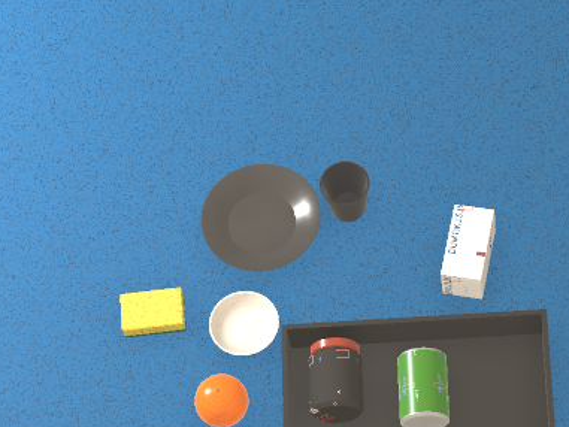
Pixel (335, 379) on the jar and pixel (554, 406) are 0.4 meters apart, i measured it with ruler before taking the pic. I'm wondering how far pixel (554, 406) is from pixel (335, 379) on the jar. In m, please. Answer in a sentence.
In the real scene, pixel (335, 379) on the jar and pixel (554, 406) are separated by 0.4 meters, point to point.
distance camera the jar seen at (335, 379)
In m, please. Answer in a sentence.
Measured from the camera, the jar seen at (335, 379) is 4.36 meters away.
